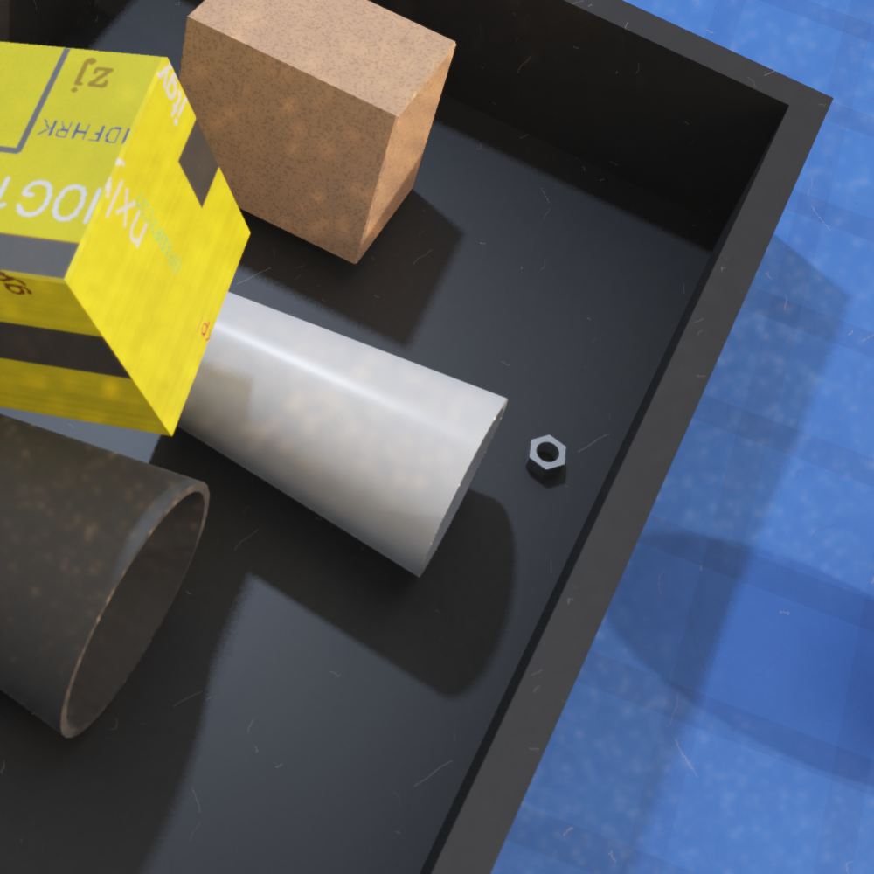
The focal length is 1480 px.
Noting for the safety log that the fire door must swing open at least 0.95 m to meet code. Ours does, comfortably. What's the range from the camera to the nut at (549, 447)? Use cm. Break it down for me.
Actual span ~ 1.3 cm
Opposite edges: (527, 454), (564, 458)
Span in pixels = sqrt((564 - 527)**2 + (458 - 454)**2) = 37 px
Depth = focal length * actual span / span in pixels = 1480 * 1.3 / 37 = 52.0 cm
